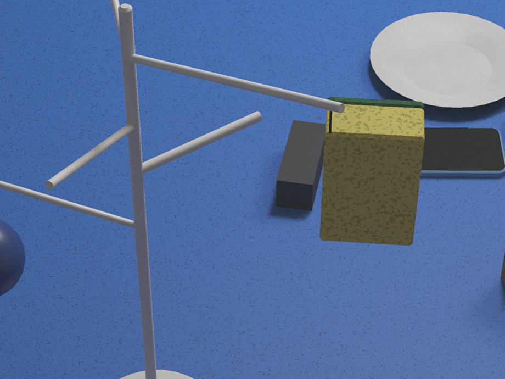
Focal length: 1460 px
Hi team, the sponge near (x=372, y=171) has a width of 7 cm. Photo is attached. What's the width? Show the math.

Real size = 7.0 cm (as stated)
So the width is 7.0 cm.
